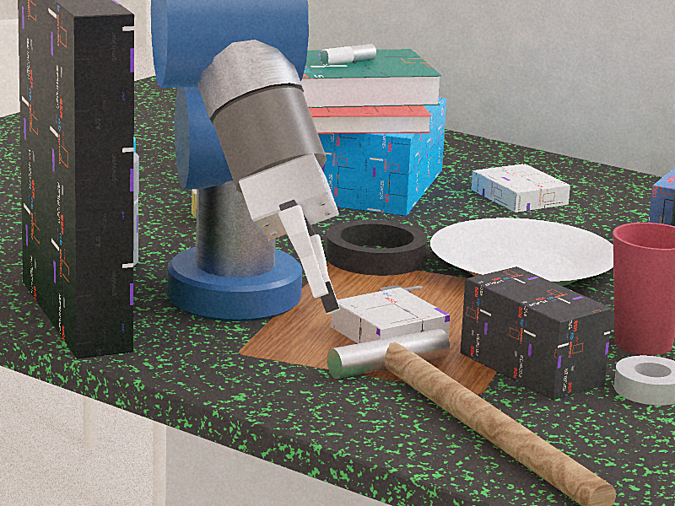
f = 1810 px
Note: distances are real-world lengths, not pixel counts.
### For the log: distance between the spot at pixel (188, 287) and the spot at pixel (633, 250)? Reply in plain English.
I'd say 0.41m.

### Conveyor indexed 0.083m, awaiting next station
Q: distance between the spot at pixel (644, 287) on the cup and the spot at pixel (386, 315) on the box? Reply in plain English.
Approximately 0.23m.

